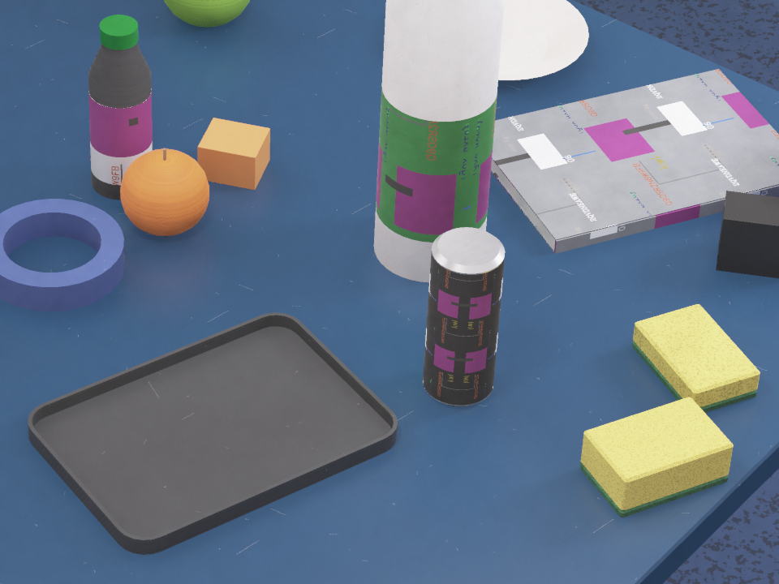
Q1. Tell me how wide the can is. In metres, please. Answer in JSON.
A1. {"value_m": 0.05}

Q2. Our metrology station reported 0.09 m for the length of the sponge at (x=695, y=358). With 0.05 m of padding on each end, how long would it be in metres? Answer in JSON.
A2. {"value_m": 0.19}

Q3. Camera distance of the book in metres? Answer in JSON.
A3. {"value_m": 2.27}

